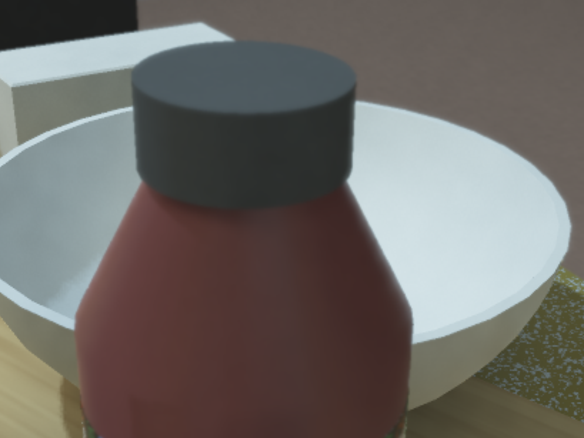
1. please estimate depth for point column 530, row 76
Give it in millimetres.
Approx. 2546 millimeters
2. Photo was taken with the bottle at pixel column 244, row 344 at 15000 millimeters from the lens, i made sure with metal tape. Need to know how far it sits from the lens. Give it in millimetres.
About 139 millimeters, going by the photo. Is 15000 millimeters a typo?
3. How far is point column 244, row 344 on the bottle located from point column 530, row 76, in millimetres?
Approx. 2501 millimeters
